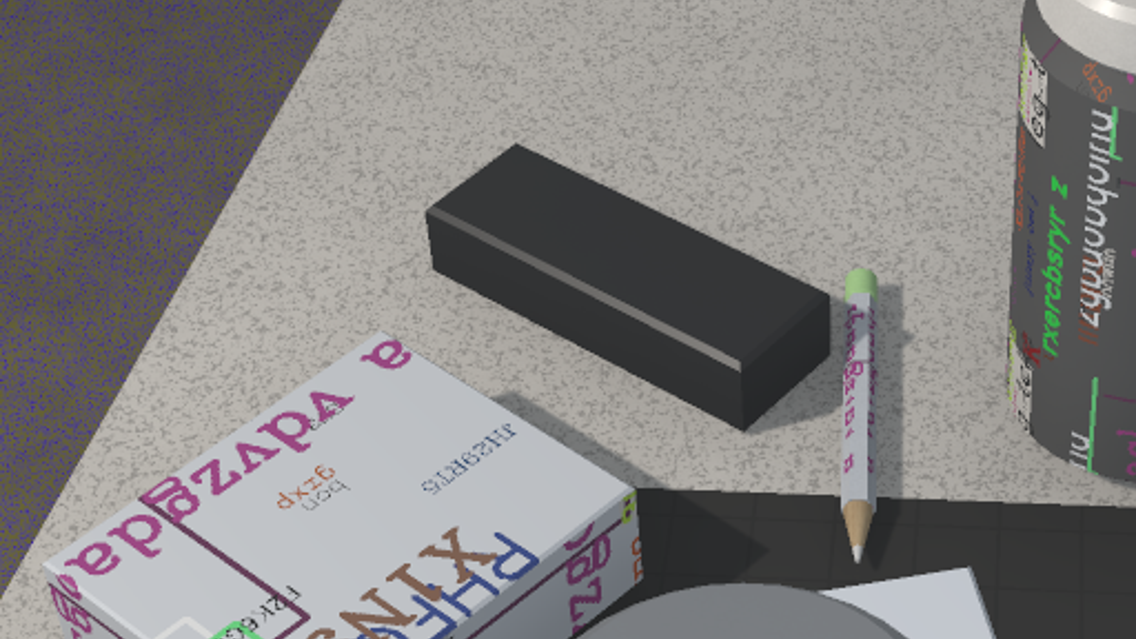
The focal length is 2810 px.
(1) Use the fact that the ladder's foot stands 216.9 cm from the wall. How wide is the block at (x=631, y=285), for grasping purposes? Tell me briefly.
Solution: Approximately 3.6 cm.
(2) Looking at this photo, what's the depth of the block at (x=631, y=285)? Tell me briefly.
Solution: It's roughly 63.5 cm from the lens.
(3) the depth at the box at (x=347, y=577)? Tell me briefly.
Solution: 56.2 cm, roughly.
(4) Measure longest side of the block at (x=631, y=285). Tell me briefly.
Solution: About 9.7 cm, I think.
